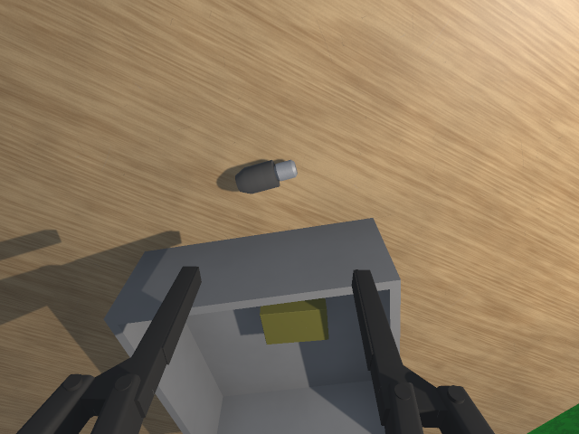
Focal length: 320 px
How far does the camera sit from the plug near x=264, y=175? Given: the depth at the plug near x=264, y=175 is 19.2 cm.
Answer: 19.2 cm
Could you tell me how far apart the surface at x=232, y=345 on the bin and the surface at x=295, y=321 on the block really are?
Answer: 8.5 cm
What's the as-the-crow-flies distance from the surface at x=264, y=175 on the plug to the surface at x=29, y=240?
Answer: 18.6 cm
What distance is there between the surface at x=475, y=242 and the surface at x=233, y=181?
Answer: 18.3 cm
